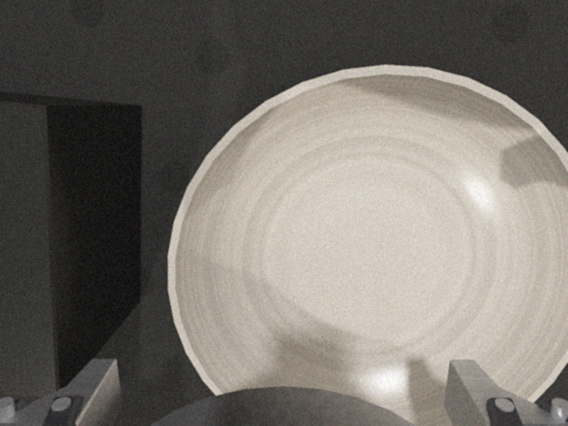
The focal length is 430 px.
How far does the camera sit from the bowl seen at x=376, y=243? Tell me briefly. The bowl seen at x=376, y=243 has a depth from the camera of 19.8 cm.
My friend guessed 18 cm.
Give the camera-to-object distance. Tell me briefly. Along the camera's viewing axis, the bowl seen at x=376, y=243 is 19.8 cm out.
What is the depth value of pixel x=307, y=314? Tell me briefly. In camera coordinates, pixel x=307, y=314 has a depth of 20.8 cm.
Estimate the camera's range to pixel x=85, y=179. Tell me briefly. Relative to the camera, pixel x=85, y=179 sits at a depth of 14.6 cm.
